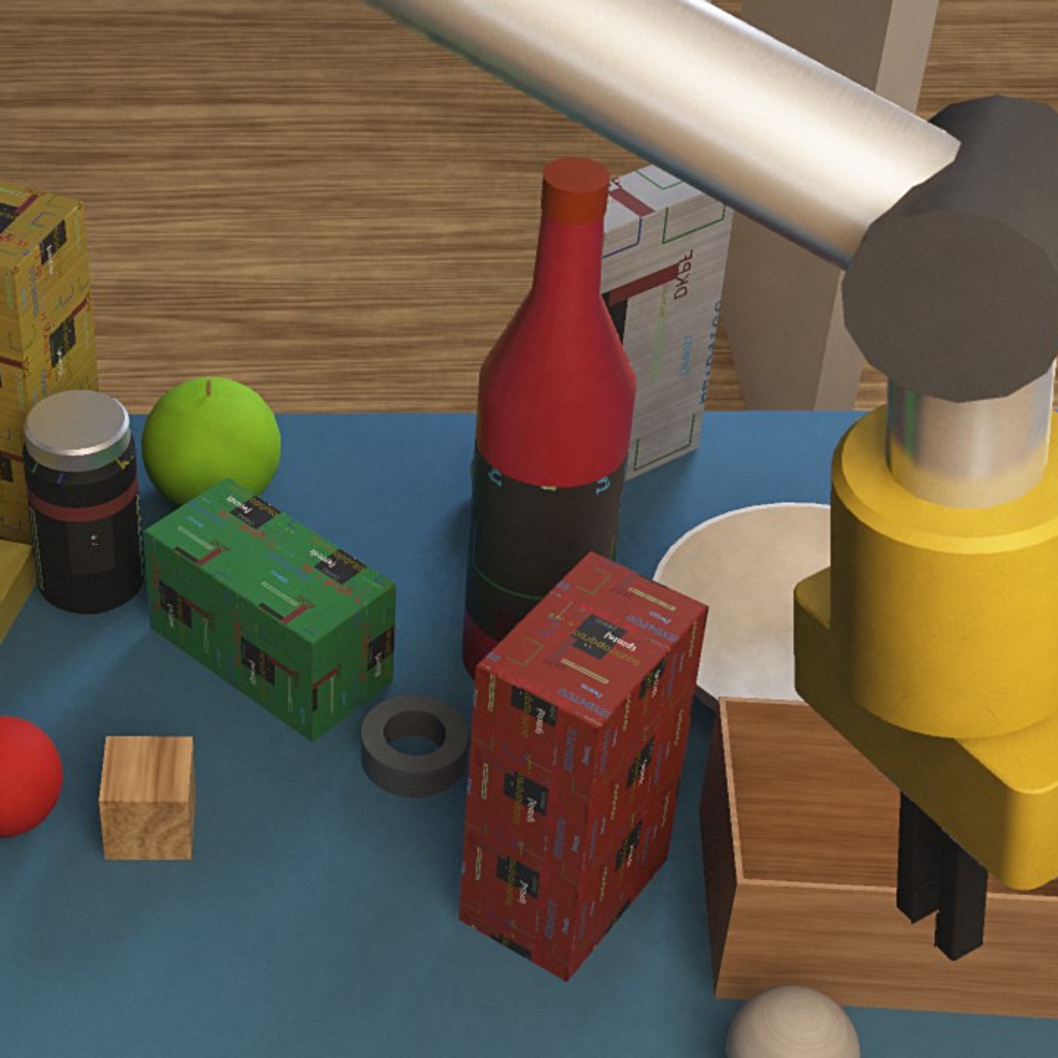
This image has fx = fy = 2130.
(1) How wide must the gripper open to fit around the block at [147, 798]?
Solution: 1.8 inches
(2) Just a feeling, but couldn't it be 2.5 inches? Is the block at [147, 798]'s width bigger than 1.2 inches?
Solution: Yes
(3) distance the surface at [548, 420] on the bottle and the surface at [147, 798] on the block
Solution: 10.3 inches
